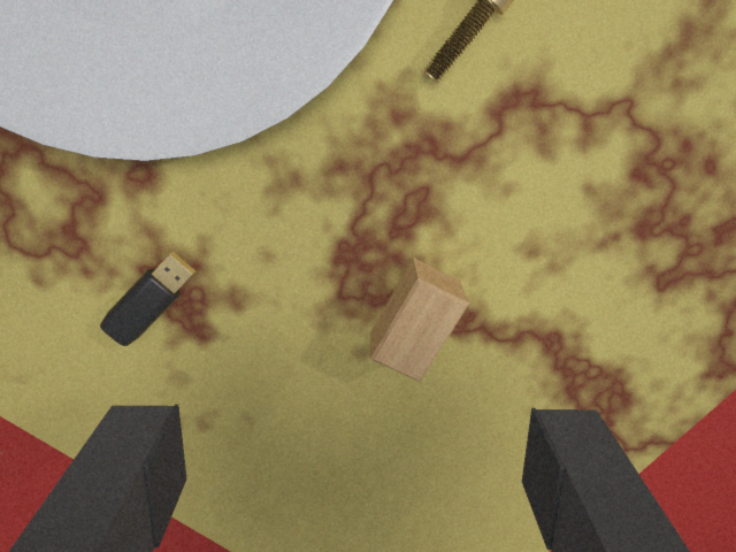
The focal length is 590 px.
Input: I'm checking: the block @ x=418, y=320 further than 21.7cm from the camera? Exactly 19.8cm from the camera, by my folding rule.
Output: no
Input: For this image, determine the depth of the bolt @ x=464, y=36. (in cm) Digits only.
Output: 18.3
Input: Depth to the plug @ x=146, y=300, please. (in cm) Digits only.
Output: 21.2
